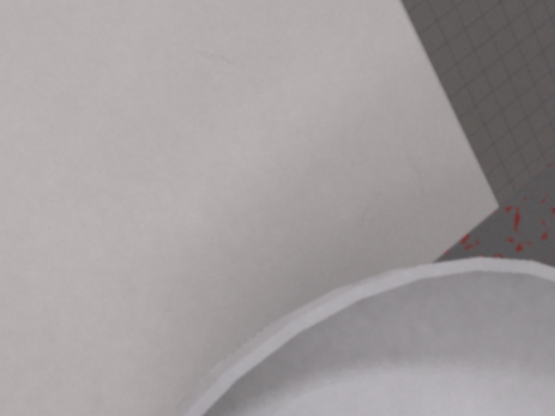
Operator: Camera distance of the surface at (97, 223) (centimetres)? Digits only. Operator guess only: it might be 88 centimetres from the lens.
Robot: 17.6
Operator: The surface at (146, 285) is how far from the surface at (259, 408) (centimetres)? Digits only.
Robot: 4.8
